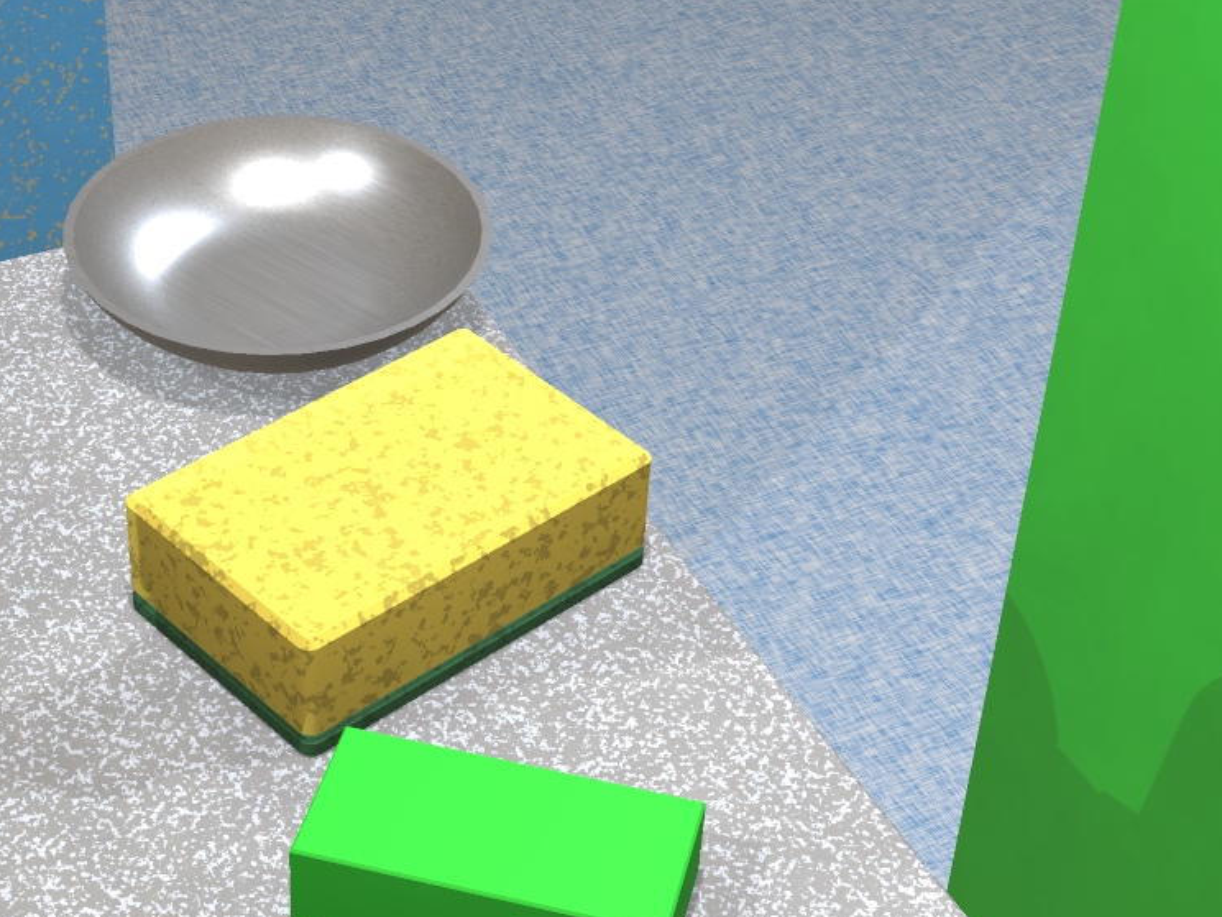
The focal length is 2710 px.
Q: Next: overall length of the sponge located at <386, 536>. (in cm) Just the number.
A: 12.1
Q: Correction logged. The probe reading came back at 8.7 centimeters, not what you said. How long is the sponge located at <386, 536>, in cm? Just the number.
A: 8.7
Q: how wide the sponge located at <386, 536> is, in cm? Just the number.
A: 5.8
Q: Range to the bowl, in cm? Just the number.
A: 58.8
